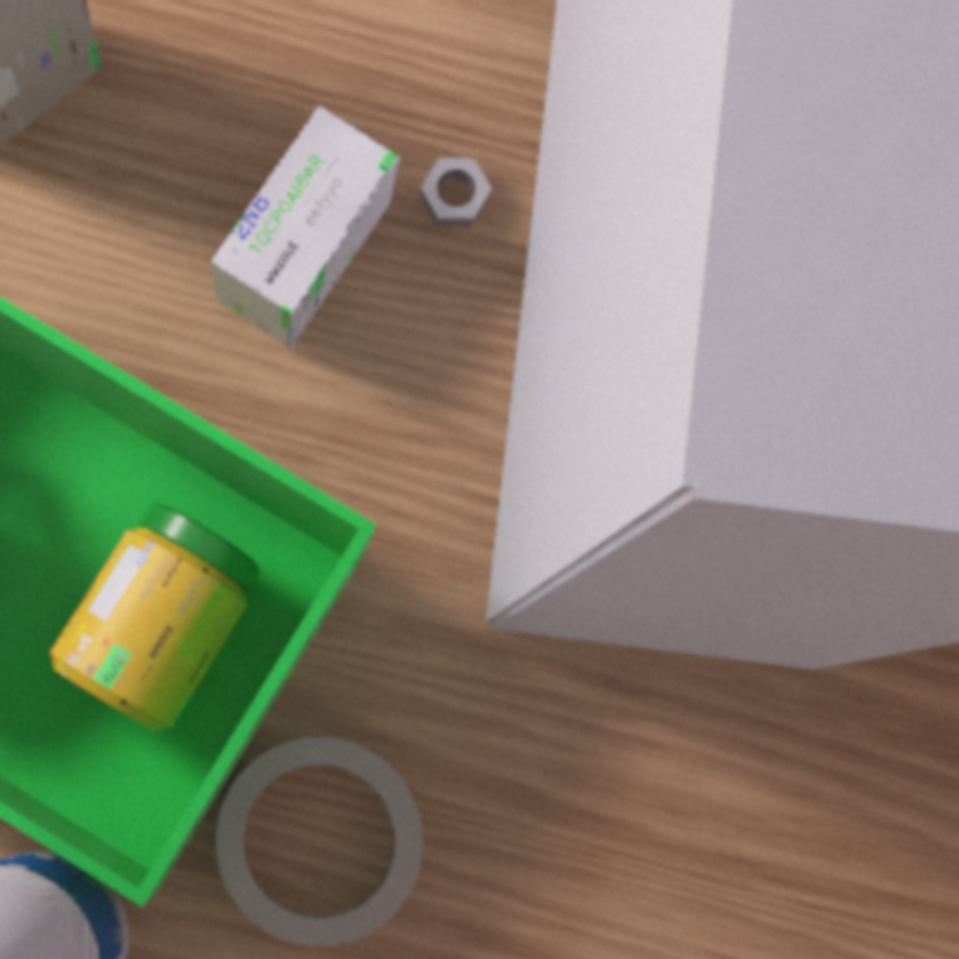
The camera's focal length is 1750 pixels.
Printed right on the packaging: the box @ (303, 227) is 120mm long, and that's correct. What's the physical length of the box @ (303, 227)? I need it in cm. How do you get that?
Physical span = 12.0 cm (your figure)
So the length is 12.0 cm.
